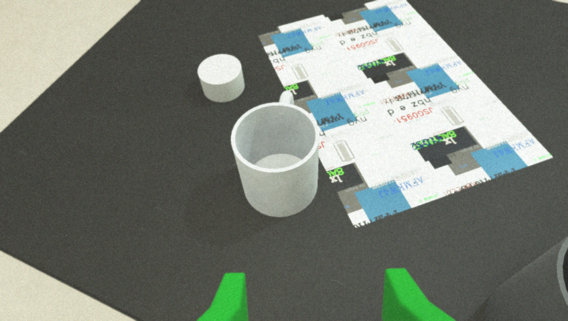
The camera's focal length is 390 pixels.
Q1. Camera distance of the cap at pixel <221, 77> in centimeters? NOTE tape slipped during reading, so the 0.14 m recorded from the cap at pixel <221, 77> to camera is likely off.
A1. Depth: 42 centimeters.

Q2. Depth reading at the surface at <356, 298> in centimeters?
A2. It's roughly 30.9 centimeters from the lens.

